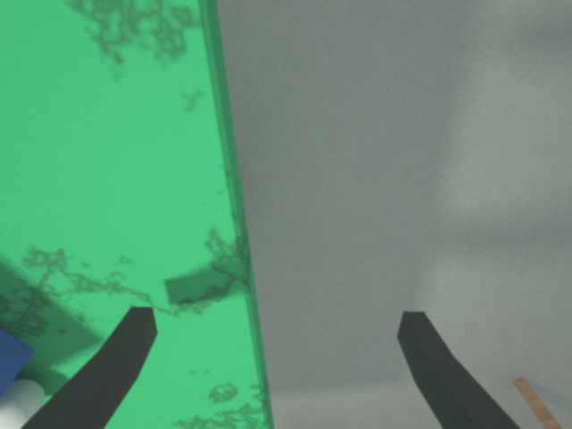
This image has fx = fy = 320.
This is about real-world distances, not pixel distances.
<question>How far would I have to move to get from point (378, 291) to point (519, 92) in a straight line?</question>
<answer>Around 75.4cm.</answer>
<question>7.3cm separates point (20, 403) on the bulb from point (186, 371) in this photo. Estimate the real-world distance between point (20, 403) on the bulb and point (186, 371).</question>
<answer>7.3cm.</answer>
